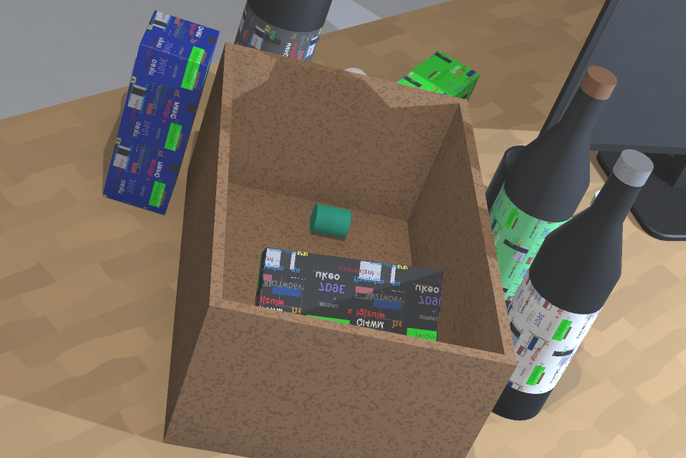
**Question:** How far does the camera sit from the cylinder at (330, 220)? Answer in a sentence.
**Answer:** I'd say 54.2 inches.

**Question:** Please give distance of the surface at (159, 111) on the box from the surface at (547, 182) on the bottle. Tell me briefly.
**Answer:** Looks like 15 inches.

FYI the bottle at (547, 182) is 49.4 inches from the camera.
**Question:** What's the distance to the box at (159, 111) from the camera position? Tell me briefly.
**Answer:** Depth: 49.9 inches.

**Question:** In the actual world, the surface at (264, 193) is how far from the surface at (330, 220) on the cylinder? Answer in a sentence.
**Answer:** It comes to 3.5 inches.

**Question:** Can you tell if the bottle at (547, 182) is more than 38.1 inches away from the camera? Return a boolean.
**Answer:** True

